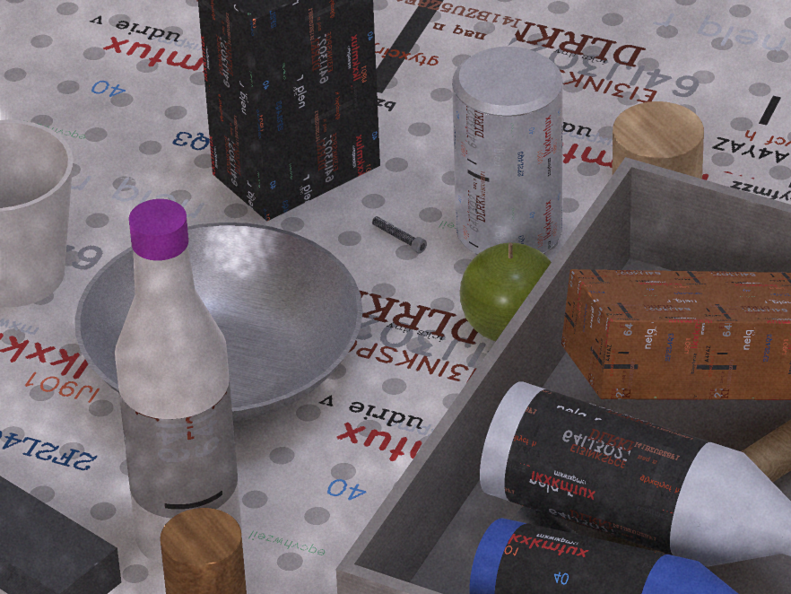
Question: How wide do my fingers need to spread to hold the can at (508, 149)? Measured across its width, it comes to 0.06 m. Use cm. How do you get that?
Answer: Physical size ~ 6.0 cm (from the question)
There's nothing to calculate: the width is 6.0 cm.
